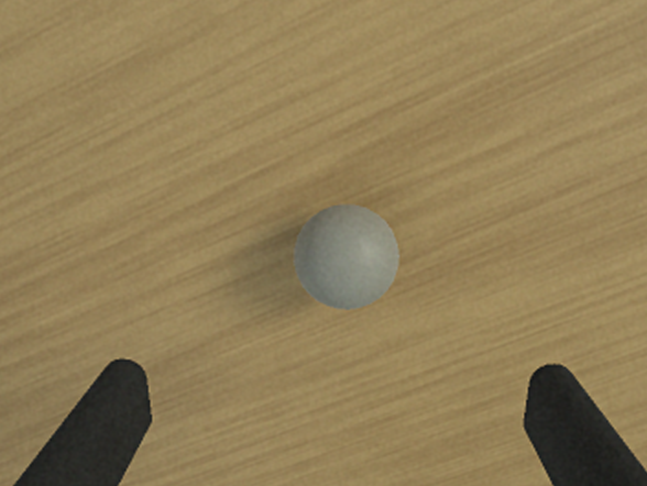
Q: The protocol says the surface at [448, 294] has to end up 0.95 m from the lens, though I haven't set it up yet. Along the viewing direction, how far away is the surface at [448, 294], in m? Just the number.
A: 0.25
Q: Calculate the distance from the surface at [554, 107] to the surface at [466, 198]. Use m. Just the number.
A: 0.06
